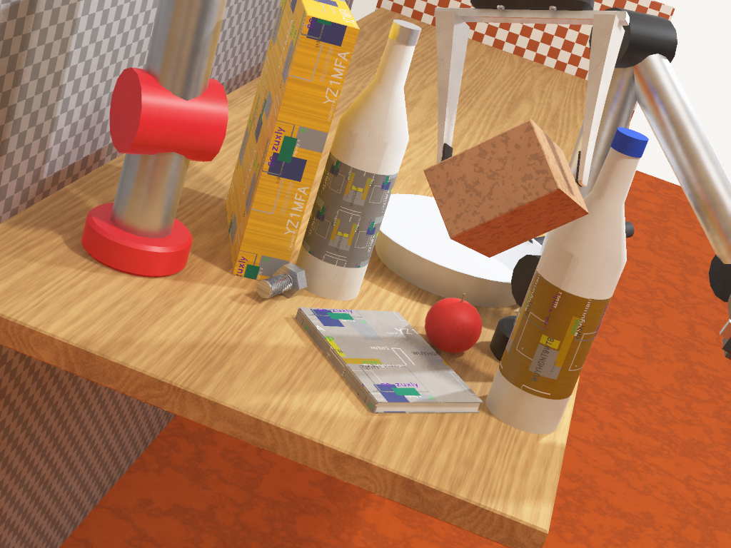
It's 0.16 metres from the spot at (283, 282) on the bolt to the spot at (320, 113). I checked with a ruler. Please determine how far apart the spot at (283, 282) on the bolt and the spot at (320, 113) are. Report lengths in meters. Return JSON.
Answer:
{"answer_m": 0.16}
